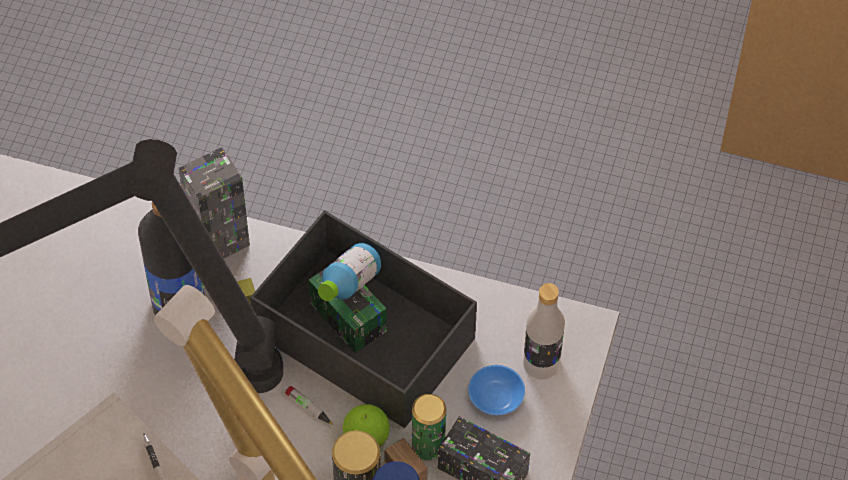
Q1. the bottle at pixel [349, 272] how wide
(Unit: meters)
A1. 0.06

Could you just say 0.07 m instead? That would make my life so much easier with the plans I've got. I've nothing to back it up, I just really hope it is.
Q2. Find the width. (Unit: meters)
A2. 0.06

